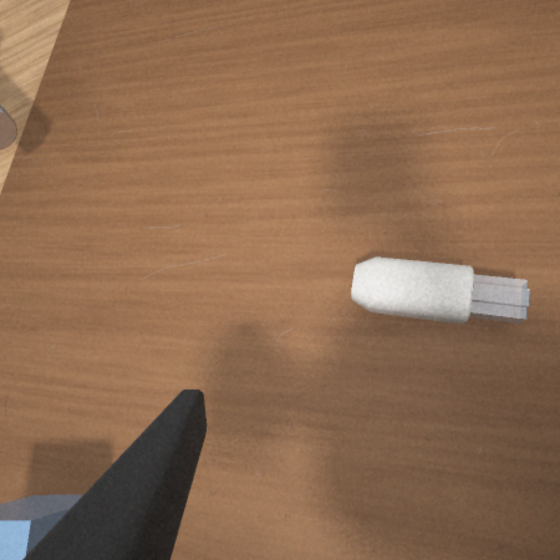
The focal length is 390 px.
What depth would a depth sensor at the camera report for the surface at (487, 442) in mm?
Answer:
About 109 mm.
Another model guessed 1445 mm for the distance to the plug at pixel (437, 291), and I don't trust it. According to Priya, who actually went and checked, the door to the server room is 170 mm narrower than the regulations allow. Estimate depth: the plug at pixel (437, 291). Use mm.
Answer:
About 111 mm.
